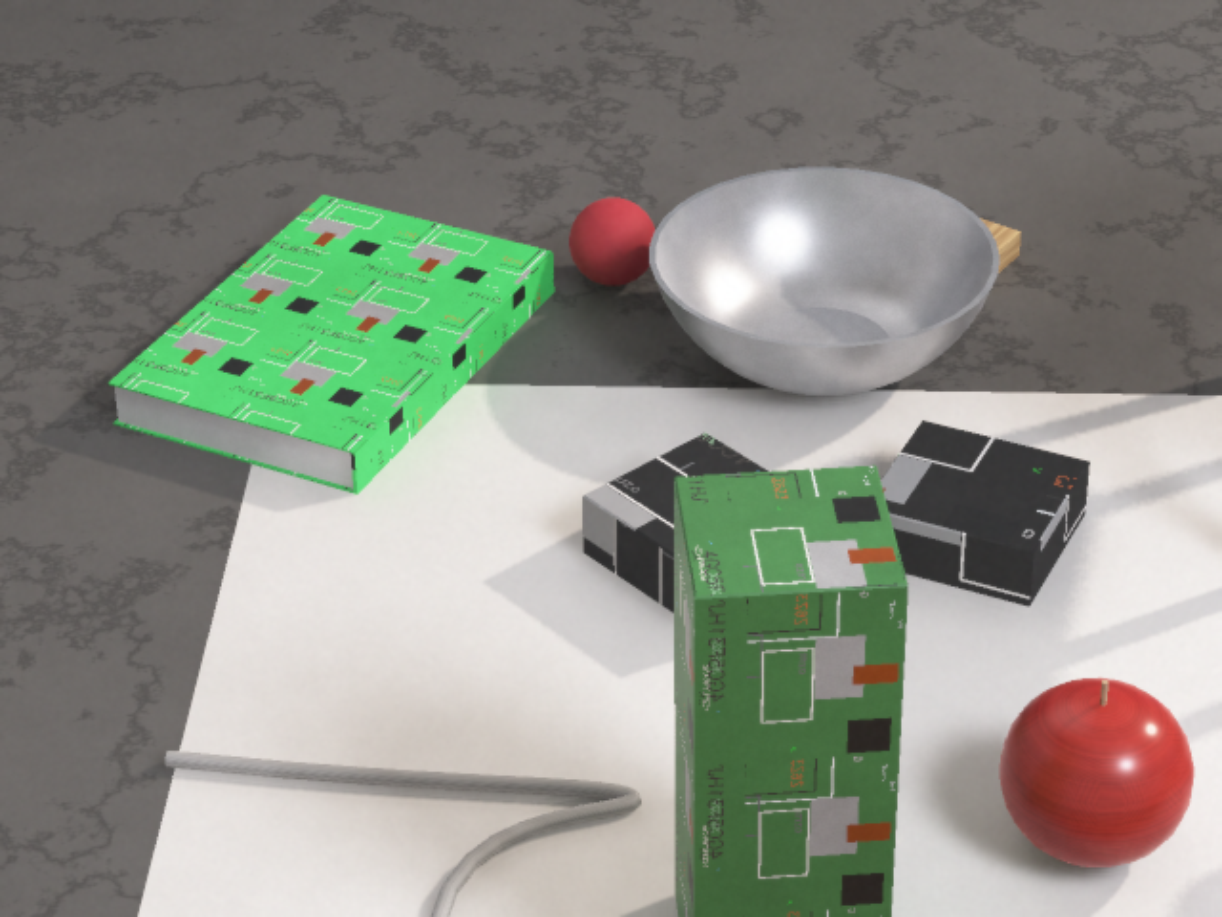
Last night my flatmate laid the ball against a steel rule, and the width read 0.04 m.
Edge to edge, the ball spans 0.04 m.
